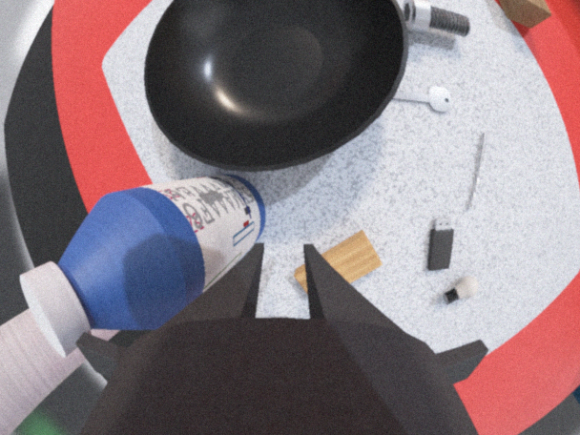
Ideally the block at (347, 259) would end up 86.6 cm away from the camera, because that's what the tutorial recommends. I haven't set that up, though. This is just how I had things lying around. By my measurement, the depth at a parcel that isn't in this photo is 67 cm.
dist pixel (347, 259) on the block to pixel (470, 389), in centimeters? ~30.2 cm
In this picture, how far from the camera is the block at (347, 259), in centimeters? ~15.8 cm
